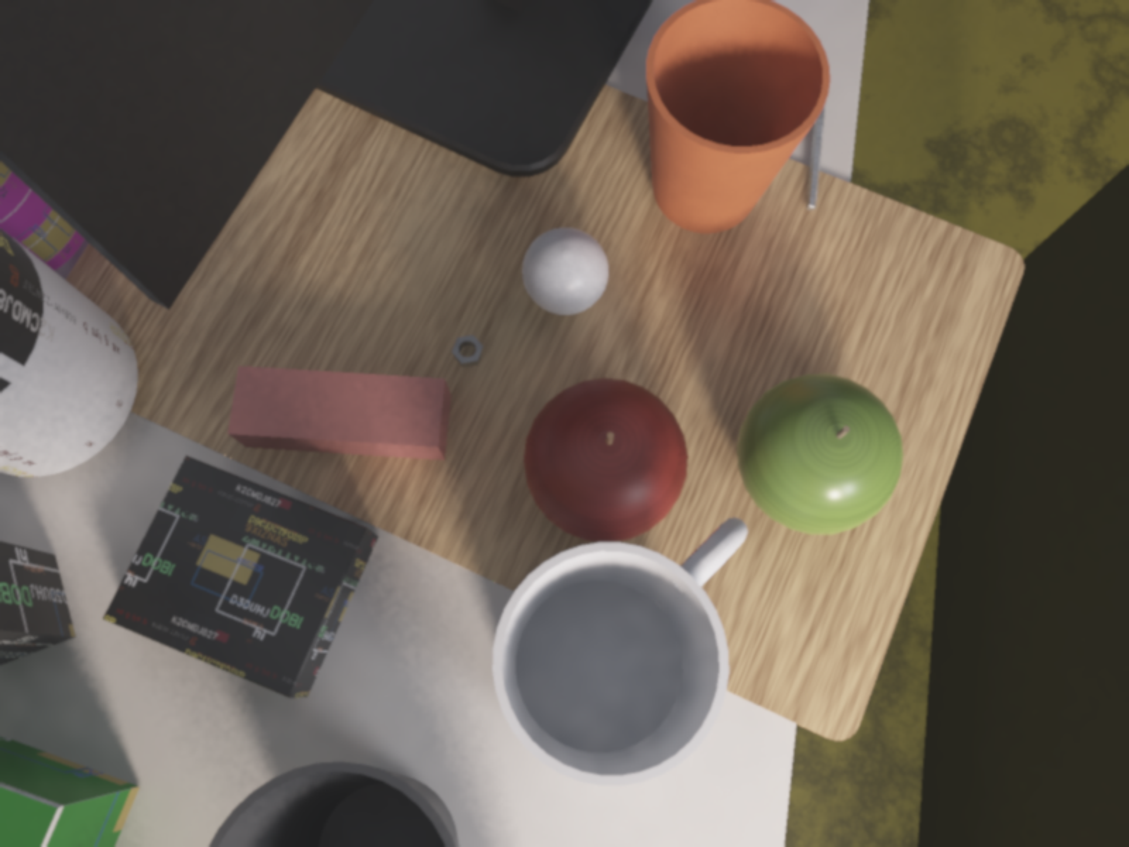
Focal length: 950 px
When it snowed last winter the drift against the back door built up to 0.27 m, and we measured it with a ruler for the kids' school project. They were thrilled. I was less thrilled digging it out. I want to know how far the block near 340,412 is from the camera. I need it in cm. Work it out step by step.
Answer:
Real size ~ 9.5 cm
Opposite edges: (232, 406), (447, 419)
Apparent size = sqrt((447 - 232)**2 + (419 - 406)**2) = 215 px
Distance from the camera = focal length * real size / apparent size = 950 * 9.5 / 215 = 42.0 cm
